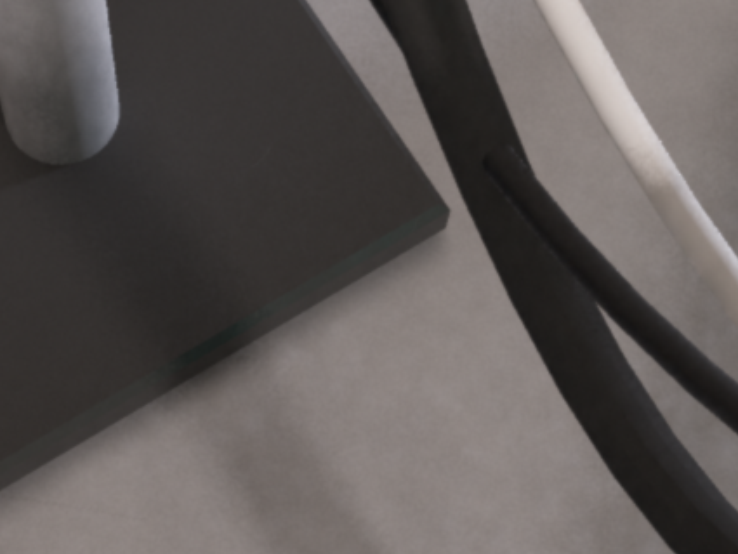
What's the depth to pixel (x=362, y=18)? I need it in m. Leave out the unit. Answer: 0.49
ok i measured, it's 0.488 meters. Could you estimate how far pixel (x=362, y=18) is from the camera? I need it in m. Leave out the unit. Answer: 0.488
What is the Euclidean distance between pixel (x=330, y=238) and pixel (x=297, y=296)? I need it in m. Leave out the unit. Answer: 0.014
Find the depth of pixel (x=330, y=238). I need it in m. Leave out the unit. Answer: 0.456
